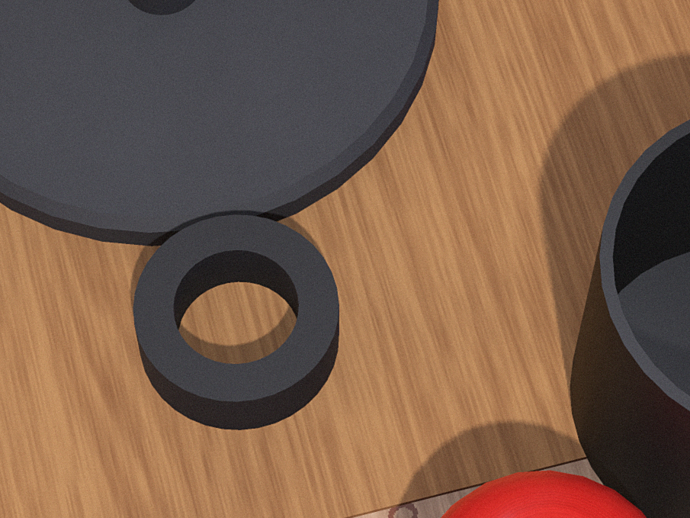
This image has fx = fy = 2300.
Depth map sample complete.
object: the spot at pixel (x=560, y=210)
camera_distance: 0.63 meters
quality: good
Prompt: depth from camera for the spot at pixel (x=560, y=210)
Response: 0.63 meters

